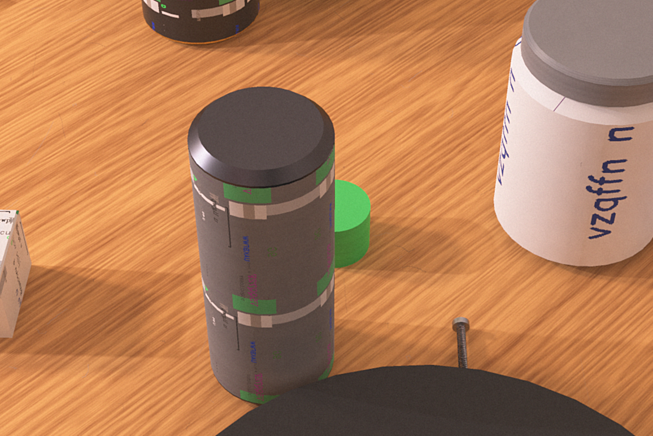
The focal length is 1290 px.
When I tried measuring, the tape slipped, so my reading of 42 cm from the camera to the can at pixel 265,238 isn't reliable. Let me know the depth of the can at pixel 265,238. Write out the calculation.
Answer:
True span ≈ 5.1 cm
Opposite edges: (198, 245), (334, 245)
Apparent span = 334 − 198 = 136 px
Depth = focal length × true span / apparent span = 1290 × 5.1 / 136 = 48.4 cm
